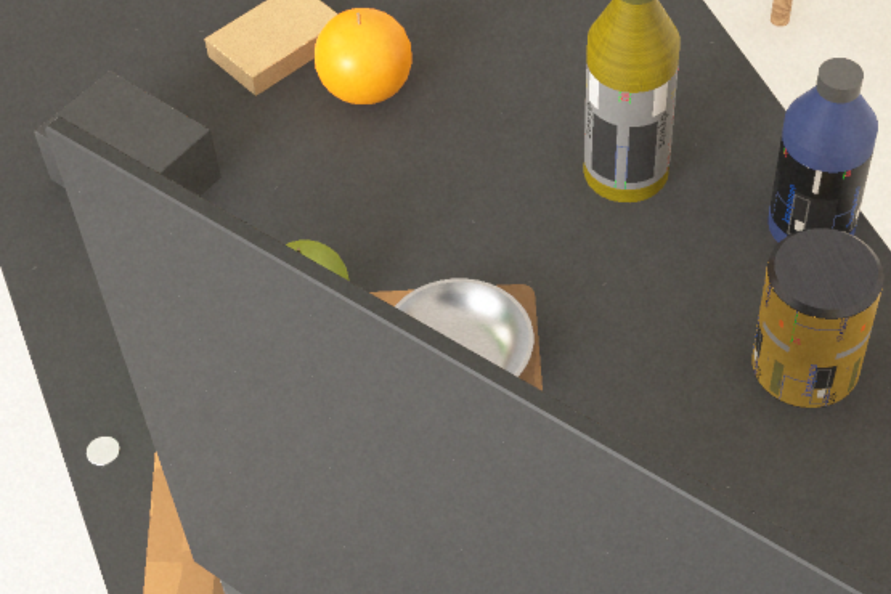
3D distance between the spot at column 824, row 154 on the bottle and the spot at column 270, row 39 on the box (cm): 46.3
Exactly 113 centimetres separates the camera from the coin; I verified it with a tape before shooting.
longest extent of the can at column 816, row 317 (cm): 12.4
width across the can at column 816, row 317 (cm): 7.1
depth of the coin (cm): 113
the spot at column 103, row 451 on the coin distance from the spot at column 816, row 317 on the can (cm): 47.9
